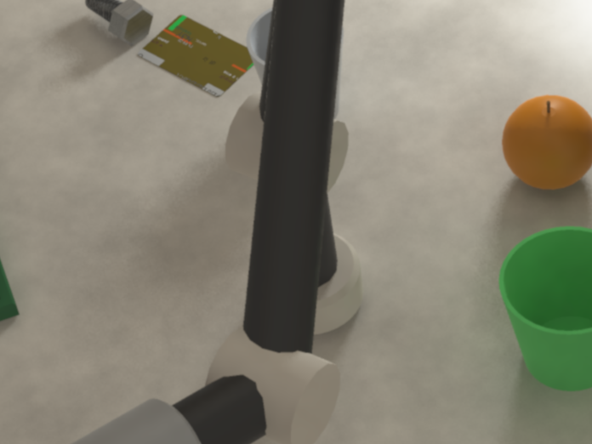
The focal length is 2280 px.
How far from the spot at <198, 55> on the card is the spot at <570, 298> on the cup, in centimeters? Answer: about 39 cm
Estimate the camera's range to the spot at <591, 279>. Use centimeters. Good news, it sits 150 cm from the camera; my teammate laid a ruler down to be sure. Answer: 150 cm
